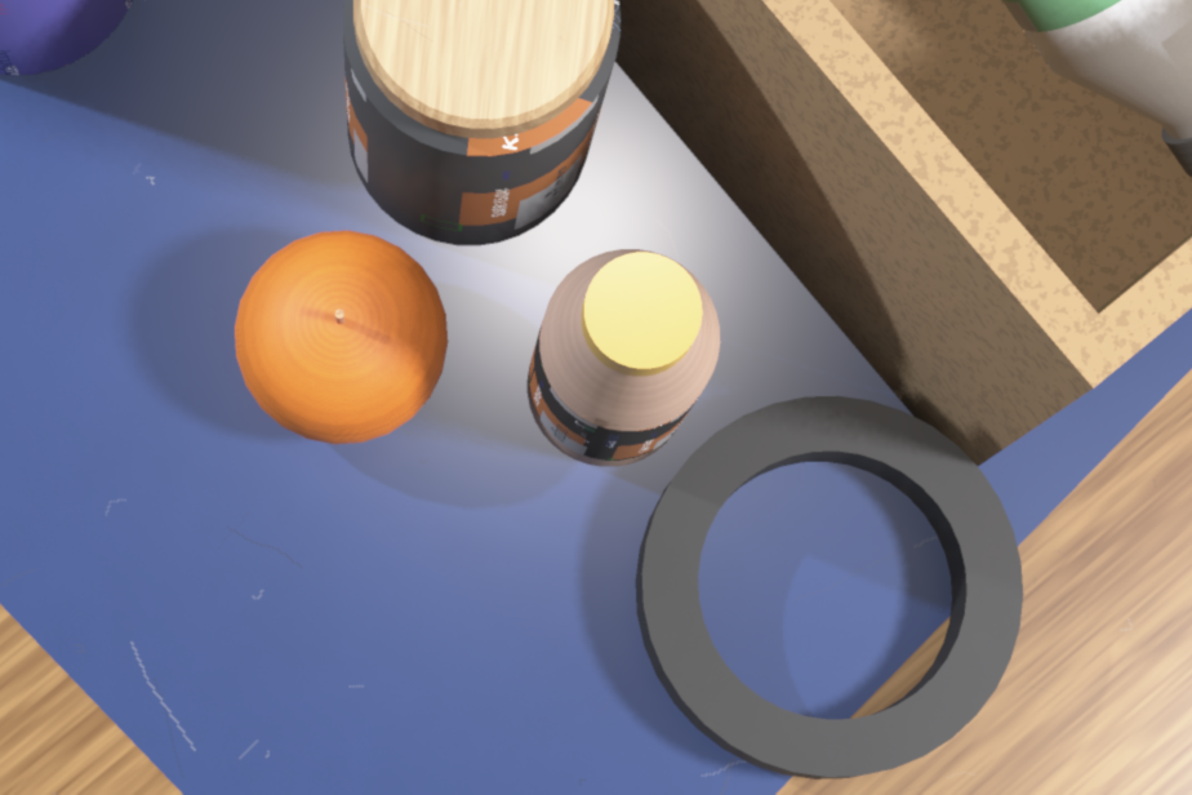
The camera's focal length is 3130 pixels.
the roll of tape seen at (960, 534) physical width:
107 mm.
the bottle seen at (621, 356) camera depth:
793 mm.
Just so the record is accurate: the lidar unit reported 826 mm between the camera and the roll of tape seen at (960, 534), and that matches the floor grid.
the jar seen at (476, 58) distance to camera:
735 mm.
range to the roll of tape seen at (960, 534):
826 mm.
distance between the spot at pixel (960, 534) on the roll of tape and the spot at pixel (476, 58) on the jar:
199 mm.
